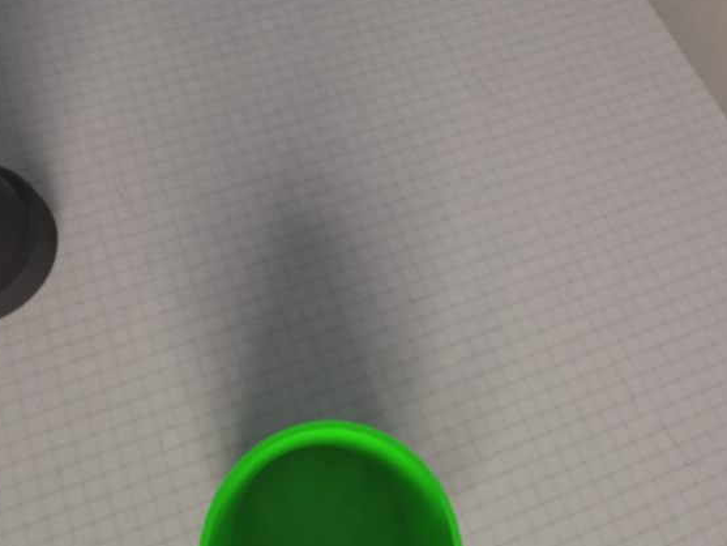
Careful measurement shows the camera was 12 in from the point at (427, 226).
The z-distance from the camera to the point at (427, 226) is 12 in.
